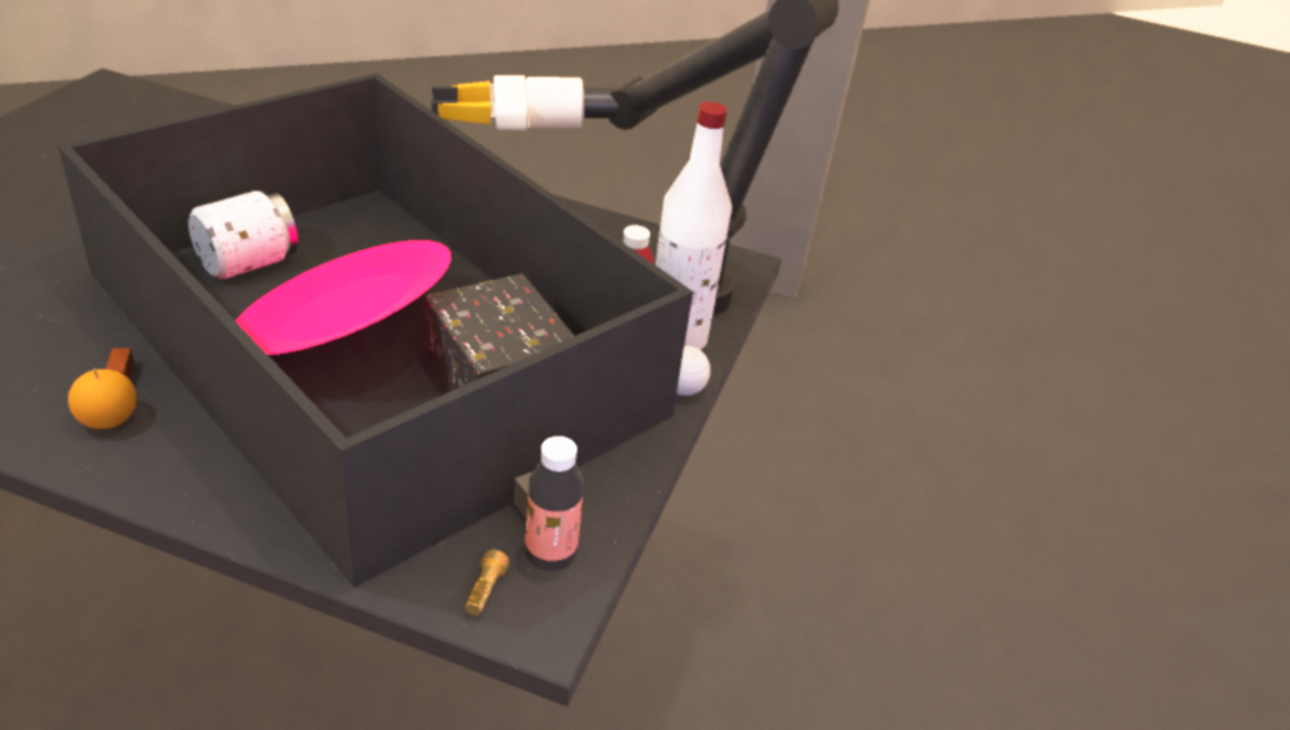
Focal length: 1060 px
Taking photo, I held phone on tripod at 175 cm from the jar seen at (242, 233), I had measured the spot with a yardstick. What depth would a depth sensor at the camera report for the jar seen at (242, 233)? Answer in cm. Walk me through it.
Depth = 175.0 cm (given)
No estimate is needed, so the answer is 175.0 cm.
